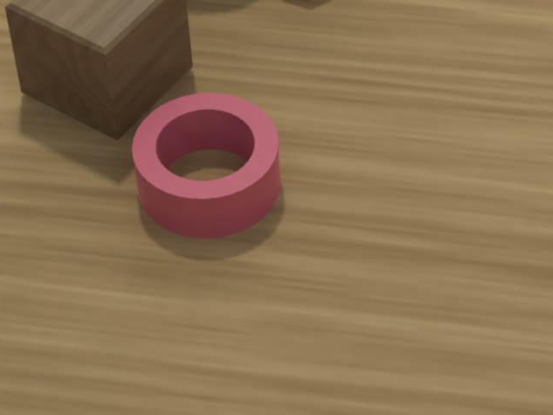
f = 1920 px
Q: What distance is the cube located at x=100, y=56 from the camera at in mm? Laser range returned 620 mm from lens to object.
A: 620 mm
